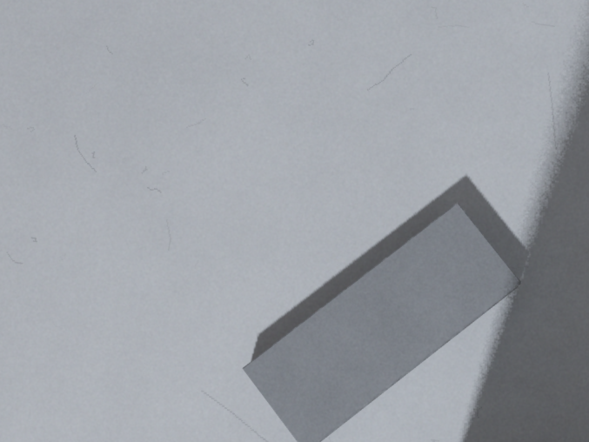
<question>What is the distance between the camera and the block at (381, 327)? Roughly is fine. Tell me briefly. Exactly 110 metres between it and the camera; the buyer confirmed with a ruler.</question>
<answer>It looks closer to 0.41 metres, so I'd double-check that 110 metres.</answer>
